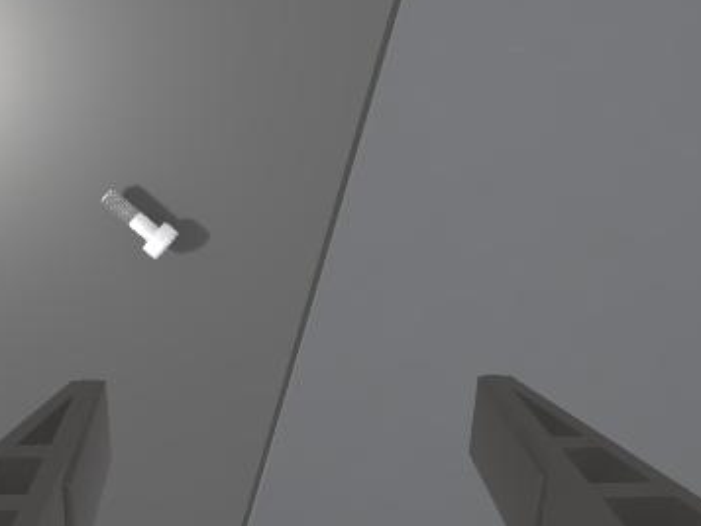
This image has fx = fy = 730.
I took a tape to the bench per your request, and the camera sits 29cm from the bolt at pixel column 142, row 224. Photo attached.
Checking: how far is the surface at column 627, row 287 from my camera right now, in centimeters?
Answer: about 111.2 centimetres
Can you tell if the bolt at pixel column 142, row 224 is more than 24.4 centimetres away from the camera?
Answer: yes
